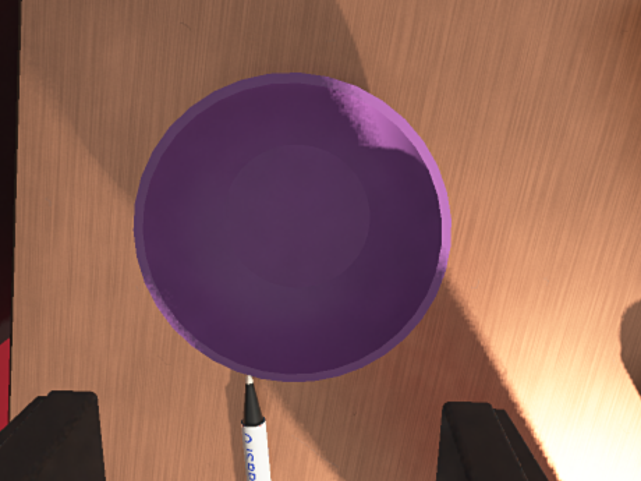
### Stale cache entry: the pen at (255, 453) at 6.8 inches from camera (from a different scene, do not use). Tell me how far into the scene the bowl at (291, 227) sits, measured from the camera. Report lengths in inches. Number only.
8.5

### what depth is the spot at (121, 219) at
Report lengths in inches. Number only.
8.6

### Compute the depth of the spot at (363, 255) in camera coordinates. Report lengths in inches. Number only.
8.5

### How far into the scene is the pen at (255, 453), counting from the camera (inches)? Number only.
9.2

